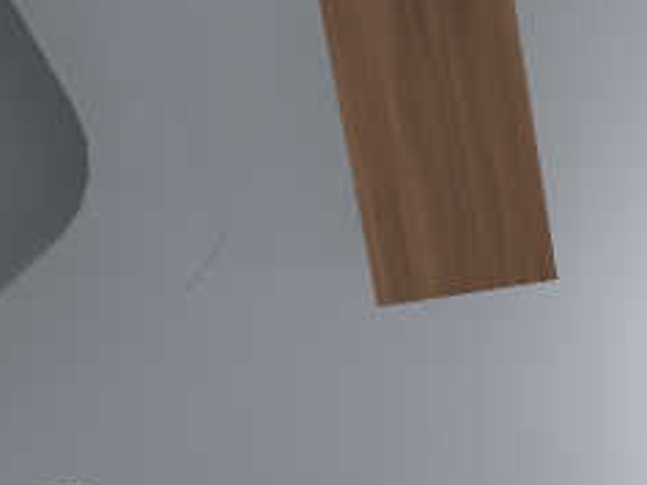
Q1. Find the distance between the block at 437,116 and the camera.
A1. 183 millimeters

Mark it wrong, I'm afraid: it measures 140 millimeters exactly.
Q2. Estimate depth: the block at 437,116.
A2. 140 millimeters

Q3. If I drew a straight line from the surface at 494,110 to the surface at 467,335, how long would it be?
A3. 38 millimeters

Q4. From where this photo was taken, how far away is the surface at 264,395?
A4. 170 millimeters

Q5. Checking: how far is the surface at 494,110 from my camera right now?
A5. 139 millimeters

